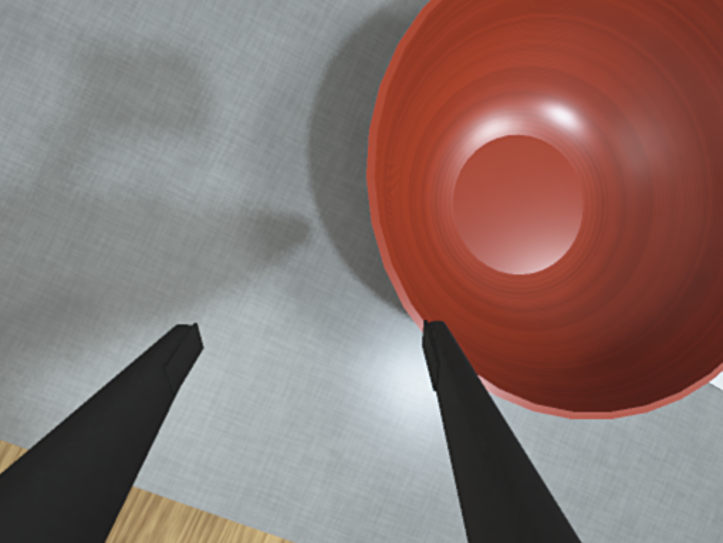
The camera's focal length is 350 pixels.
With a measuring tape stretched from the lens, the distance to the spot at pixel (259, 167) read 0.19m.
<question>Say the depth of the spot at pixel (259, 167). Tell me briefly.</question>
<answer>The distance between the lens and the spot at pixel (259, 167) is 0.19m.</answer>
